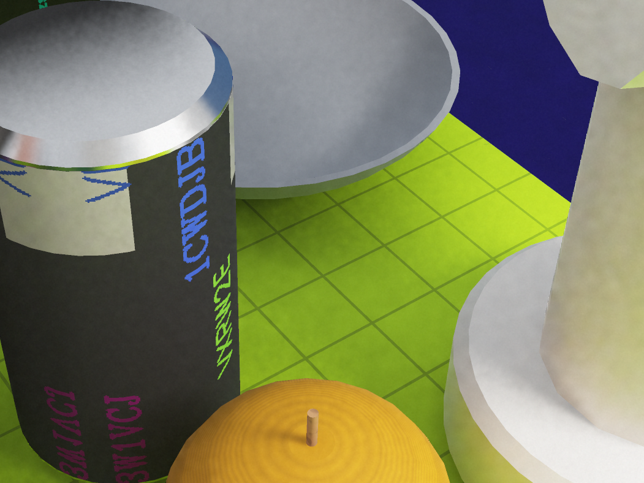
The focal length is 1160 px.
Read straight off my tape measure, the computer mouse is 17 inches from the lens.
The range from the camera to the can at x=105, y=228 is 10.2 inches.
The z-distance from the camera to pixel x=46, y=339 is 11.3 inches.
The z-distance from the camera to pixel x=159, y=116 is 10 inches.
